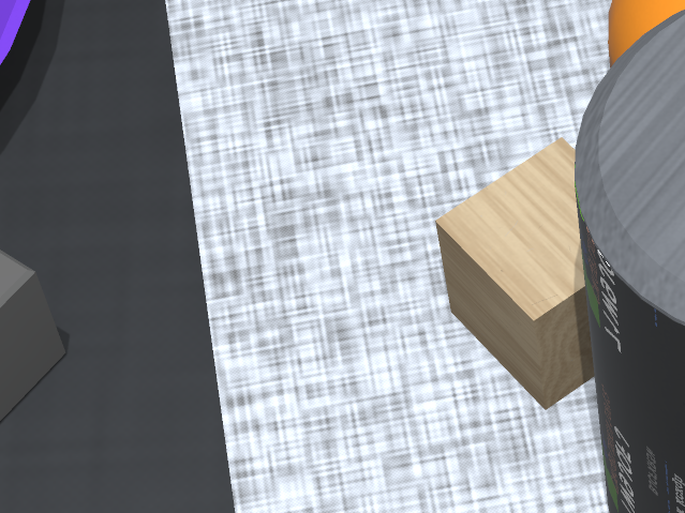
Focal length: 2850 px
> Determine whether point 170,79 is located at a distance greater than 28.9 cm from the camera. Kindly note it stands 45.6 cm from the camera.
yes
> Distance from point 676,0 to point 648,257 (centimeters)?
8.8 cm
